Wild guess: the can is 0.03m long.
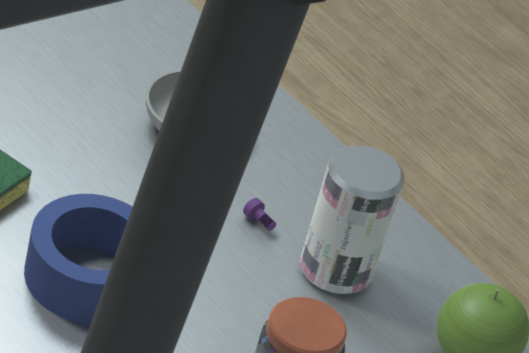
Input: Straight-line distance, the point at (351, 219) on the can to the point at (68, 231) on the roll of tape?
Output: 0.24m.
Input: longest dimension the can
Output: 0.13m.
